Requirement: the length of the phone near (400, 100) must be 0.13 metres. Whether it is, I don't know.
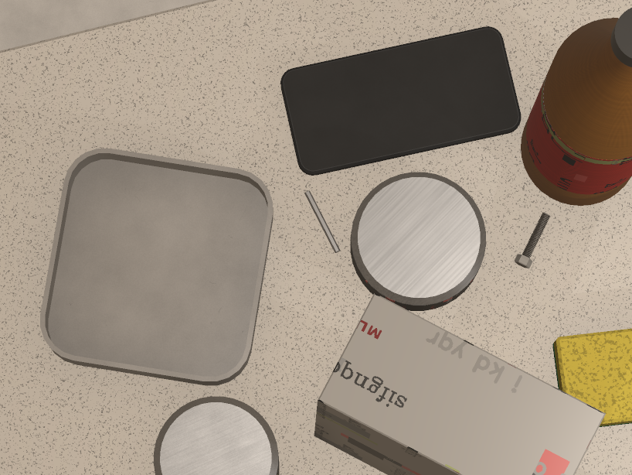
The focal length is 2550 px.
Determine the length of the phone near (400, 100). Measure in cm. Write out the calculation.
Depth ≈ 164.1 cm
Endpoints: (289, 125), (511, 76)
Apparent size = √((511 − 289)² + (125 − 76)²) = 227 px
Actual size = depth × apparent size / focal length = 164.1 × 227 / 2550 = 14.6 cm
